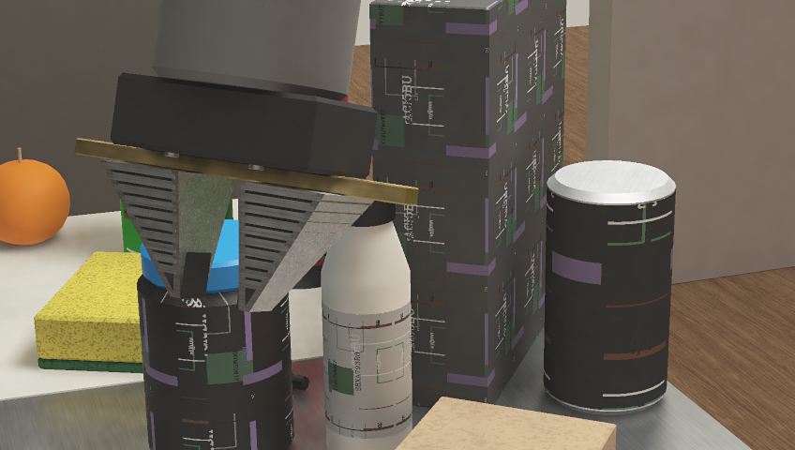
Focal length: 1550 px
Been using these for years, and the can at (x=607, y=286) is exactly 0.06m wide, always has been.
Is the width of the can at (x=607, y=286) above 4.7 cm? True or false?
True
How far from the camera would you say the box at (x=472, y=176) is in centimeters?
~71.6 cm
